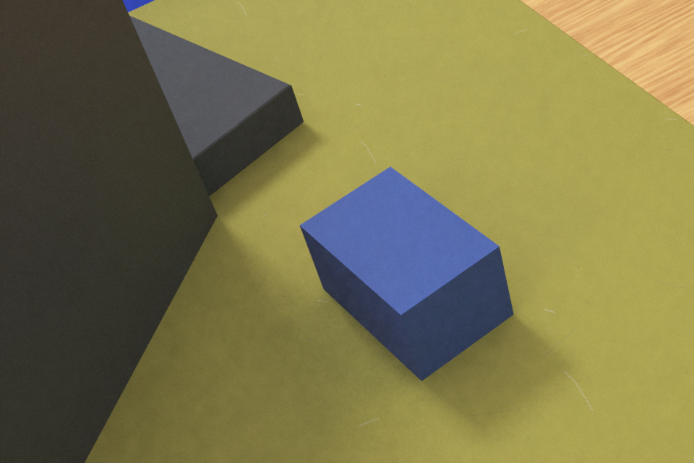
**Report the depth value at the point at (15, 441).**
Depth: 15.9 inches.

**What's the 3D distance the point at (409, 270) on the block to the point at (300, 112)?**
approx 6.9 inches

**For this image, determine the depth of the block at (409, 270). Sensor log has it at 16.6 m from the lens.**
Roughly 16.6 inches. The 16.6 m figure must have the wrong number or unit.

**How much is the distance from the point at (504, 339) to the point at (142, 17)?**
That's roughly 14.9 inches.

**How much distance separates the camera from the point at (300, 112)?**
Roughly 22.5 inches from the viewpoint.

